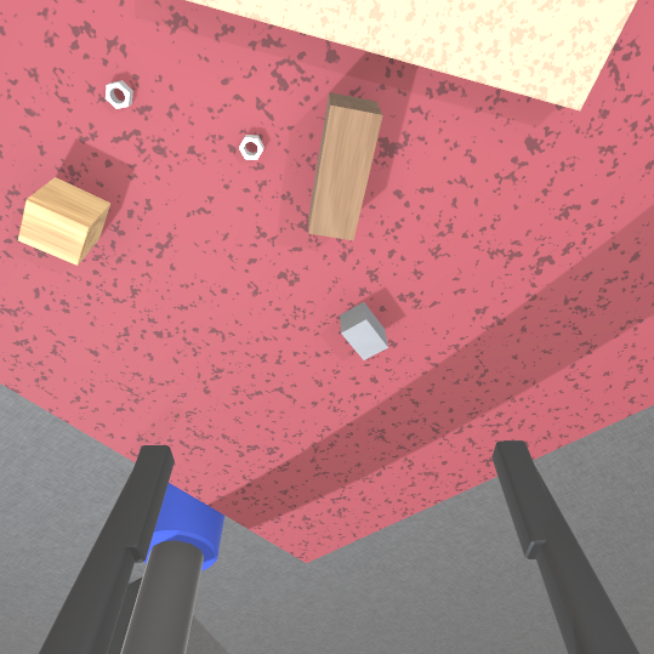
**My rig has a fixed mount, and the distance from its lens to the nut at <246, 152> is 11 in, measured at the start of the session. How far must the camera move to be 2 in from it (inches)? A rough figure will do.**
That would be 9 in.

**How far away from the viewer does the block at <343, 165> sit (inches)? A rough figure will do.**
Depth: 10 in.

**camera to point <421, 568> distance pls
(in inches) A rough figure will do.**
The camera is 78 in from point <421, 568>.

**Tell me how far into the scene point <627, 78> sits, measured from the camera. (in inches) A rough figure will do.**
The depth is 10 in.

